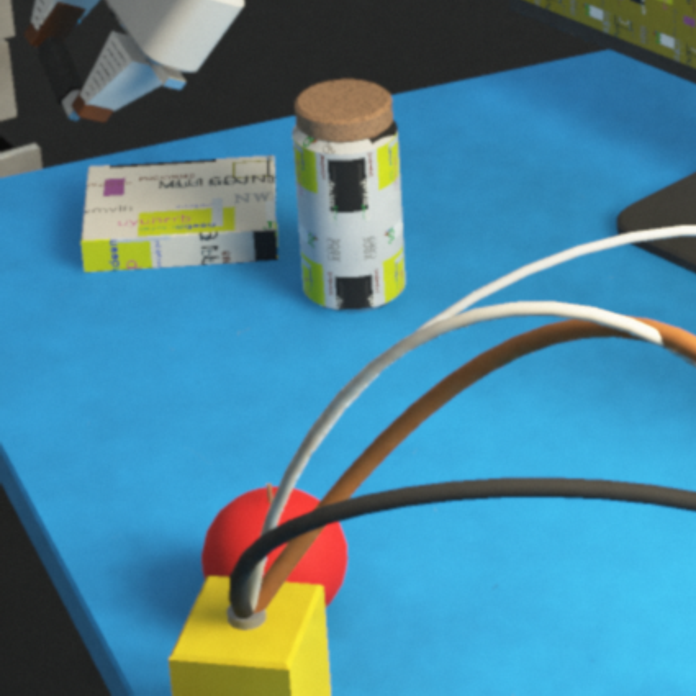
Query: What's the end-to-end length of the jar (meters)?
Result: Approx. 0.14 m
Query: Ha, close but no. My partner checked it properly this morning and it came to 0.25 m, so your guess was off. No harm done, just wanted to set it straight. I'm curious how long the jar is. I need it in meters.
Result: 0.25 m
